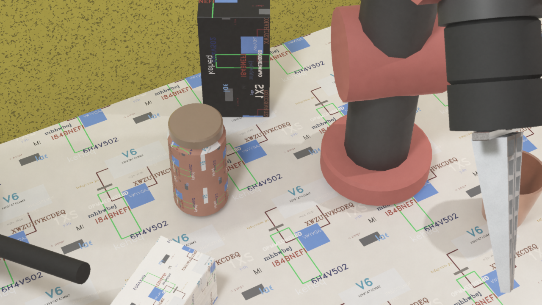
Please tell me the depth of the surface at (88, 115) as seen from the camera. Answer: 1202 millimetres
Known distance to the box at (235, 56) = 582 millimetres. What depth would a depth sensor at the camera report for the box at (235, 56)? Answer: 582 millimetres
